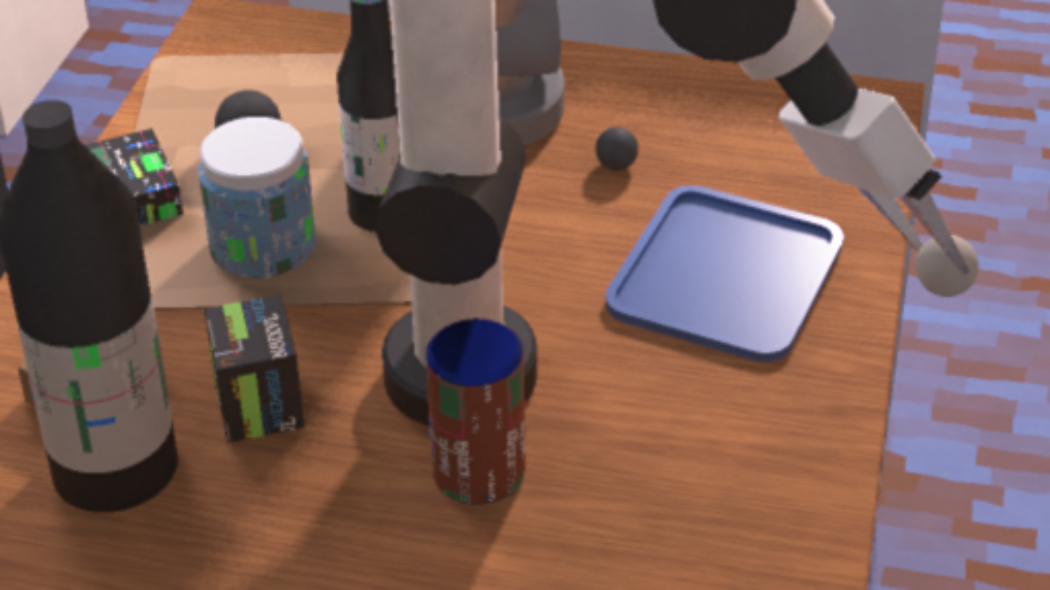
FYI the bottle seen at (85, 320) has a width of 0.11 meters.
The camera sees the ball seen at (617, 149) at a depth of 2.17 meters.
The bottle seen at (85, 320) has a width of 0.11 meters.
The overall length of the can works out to 0.17 meters.
